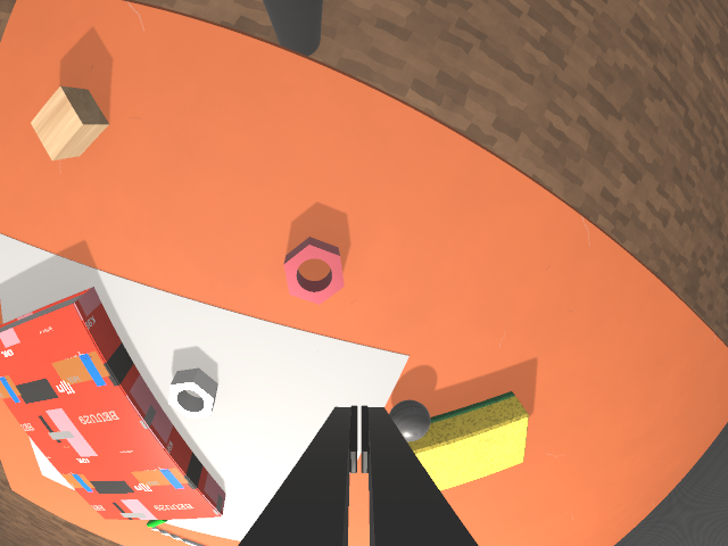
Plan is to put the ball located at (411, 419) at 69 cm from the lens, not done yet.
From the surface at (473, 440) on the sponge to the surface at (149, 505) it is 29.6 cm.
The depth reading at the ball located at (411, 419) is 24.4 cm.
